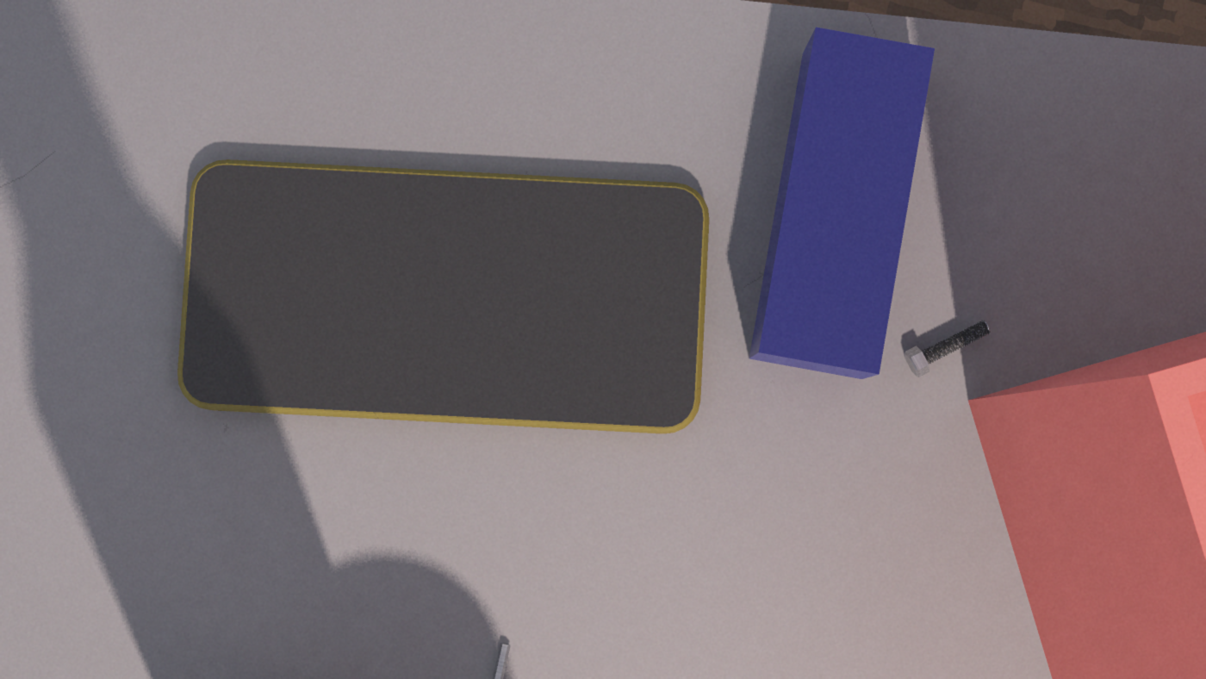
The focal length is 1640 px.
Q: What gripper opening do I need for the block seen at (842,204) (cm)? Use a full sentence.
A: For the block seen at (842,204), the width is 3.8 cm.
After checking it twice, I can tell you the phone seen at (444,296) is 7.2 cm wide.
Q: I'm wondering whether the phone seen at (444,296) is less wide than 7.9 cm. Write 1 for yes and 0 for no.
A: 1
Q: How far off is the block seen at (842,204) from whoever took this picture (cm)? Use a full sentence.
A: Along the camera's viewing axis, the block seen at (842,204) is 44.9 cm out.
